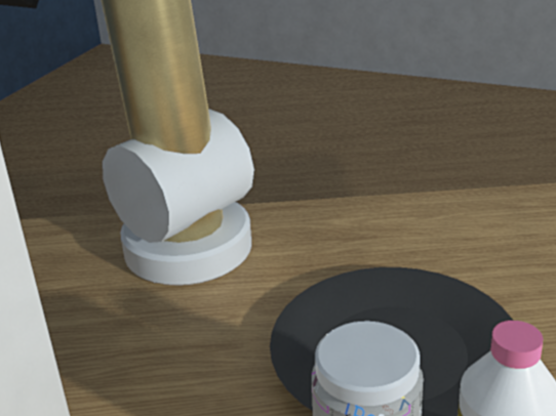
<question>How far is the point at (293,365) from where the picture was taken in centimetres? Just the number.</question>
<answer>65</answer>
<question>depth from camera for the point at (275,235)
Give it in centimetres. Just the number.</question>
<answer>85</answer>
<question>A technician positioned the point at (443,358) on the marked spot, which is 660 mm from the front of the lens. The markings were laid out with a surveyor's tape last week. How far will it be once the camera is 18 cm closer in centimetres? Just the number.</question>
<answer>48</answer>
